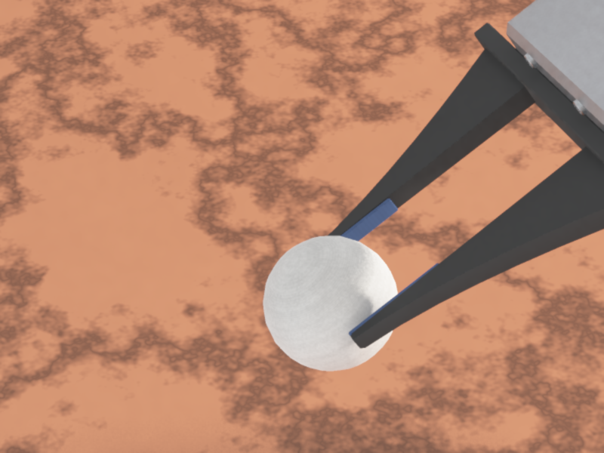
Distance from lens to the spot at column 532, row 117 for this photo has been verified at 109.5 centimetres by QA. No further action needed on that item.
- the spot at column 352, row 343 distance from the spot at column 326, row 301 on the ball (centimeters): 1.5
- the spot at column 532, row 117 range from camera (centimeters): 109.5
